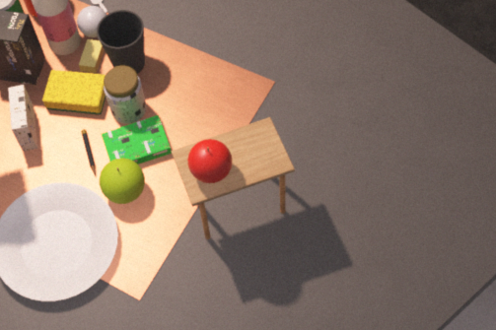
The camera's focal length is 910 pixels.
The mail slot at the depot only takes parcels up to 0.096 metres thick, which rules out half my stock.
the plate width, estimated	0.2 metres.
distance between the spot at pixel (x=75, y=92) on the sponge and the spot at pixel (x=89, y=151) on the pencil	0.11 metres.
